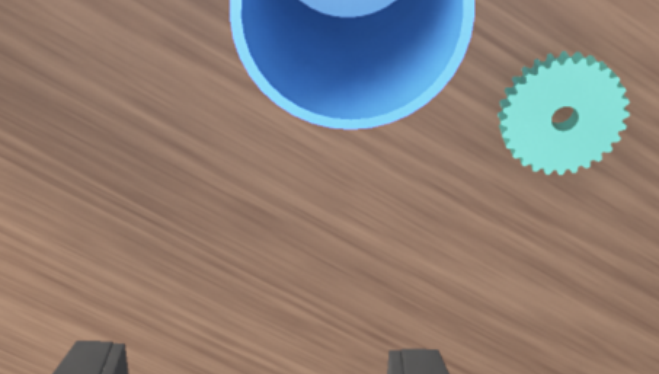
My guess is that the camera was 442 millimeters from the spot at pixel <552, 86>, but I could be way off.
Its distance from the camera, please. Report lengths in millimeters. 340 millimeters.
